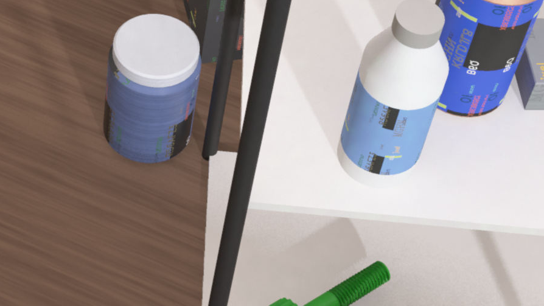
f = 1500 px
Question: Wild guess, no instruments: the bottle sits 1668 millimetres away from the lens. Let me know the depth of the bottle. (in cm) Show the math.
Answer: Real span ~ 5.3 cm
Edges: (356, 79), (437, 106)
Span in the image = sqrt((437 - 356)**2 + (106 - 79)**2) = 85 px
Depth = focal length * real span / span in the image = 1500 * 5.3 / 85 = 93.5 cm
